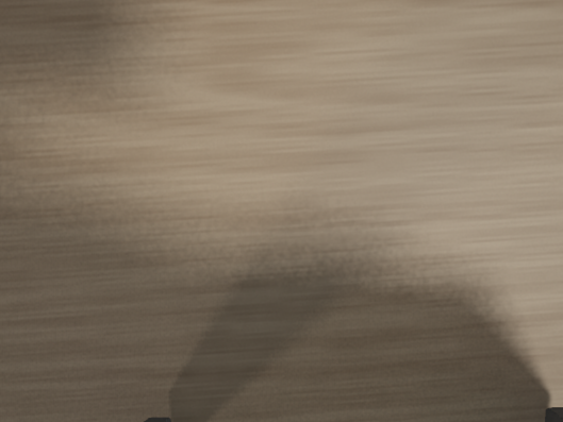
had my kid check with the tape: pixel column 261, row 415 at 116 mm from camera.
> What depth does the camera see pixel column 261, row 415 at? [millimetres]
Depth: 116 mm.
